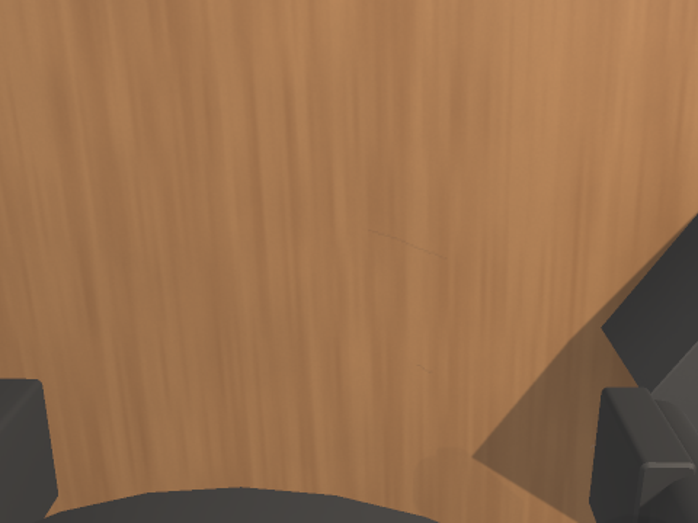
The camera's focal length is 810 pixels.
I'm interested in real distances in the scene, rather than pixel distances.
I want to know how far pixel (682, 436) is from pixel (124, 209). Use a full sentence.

Measured in 3D, the distance from pixel (682, 436) to pixel (124, 209) is 6.4 inches.

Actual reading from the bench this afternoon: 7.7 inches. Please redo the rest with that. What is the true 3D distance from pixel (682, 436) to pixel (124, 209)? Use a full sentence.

From pixel (682, 436) to pixel (124, 209) it is 7.7 inches.

